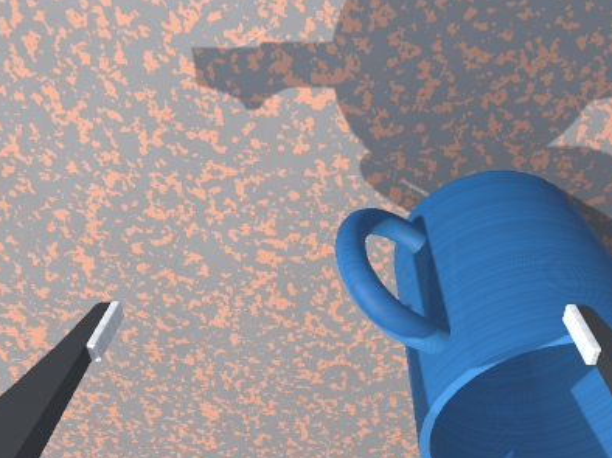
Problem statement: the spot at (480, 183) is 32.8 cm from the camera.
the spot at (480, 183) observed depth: 32.8 cm
